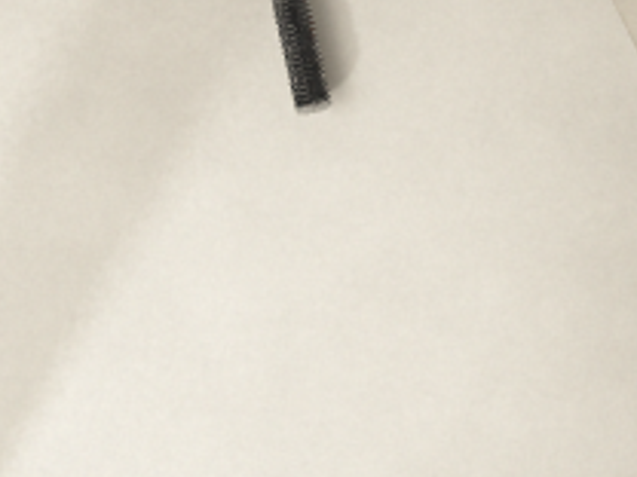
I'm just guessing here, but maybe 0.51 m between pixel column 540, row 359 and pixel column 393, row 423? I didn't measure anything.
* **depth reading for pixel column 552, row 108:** 0.374 m
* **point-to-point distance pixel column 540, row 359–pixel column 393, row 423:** 0.066 m
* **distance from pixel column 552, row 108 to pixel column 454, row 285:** 0.085 m
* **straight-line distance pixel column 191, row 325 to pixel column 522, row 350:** 0.138 m
